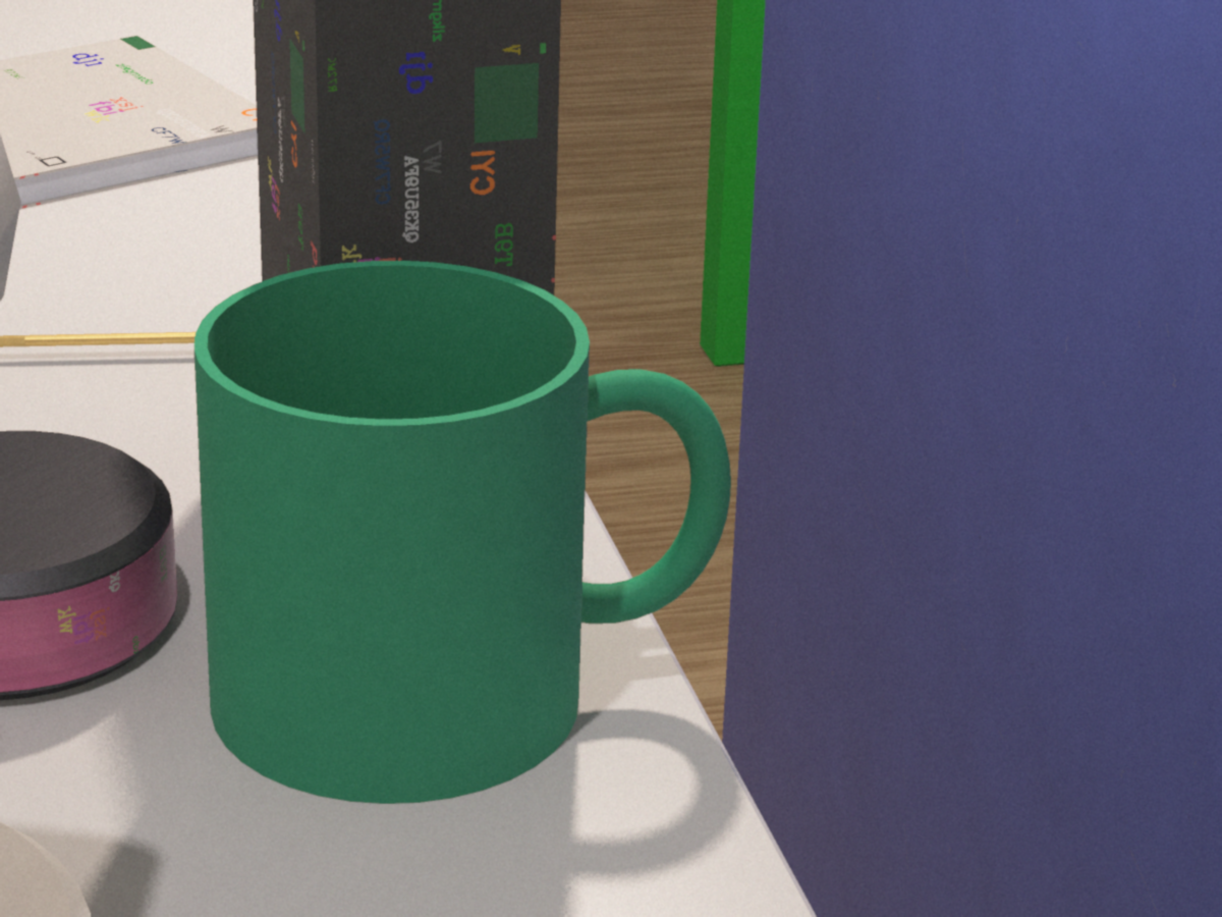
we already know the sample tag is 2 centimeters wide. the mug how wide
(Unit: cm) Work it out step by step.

Depth ≈ 62.8 cm
Edge pixels: (203, 540), (726, 516)
Apparent size = sqrt((726 - 203)^2 + (540 - 516)^2) = 524 px
Focal length ≈ 2670 px
True size = depth * apparent size / focal length = 62.8 * 524 / 2670 = 12.3 cm
